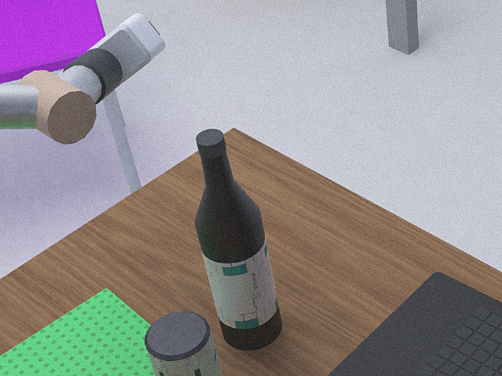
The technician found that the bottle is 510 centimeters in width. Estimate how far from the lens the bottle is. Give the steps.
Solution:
510 centimeters can't be right, so I'll go by the picture.
Real size: about 7.4 cm
Edge pixels: (200, 247), (263, 231)
Size in the image = sqrt((263 - 200)^2 + (247 - 231)^2) = 65 px
Focal length: about 1040 px
Distance = focal length * real size / size in the image = 1040 * 7.4 / 65 = 118.4 cm
